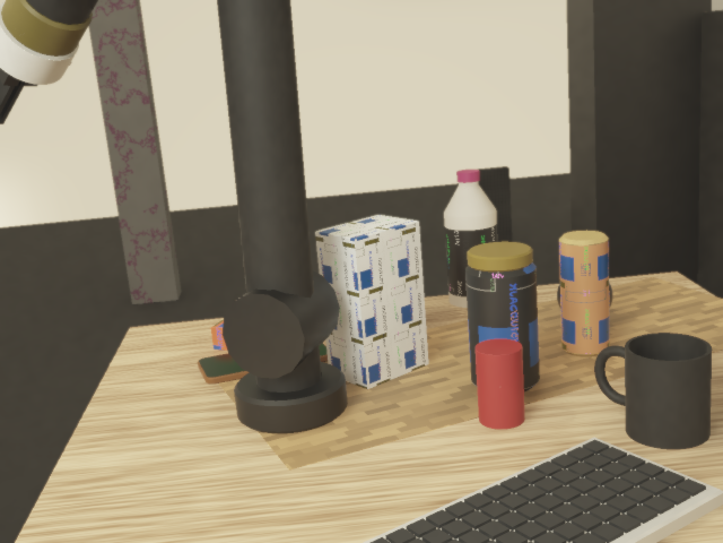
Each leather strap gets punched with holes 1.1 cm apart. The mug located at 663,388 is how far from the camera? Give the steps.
True size ≈ 10.4 cm
Endpoints: (601, 390), (711, 390)
Size in the image = 711 - 601 = 110 px
Focal length ≈ 910 px
Depth = focal length · true size / size in the image = 910 · 10.4 / 110 = 86.0 cm
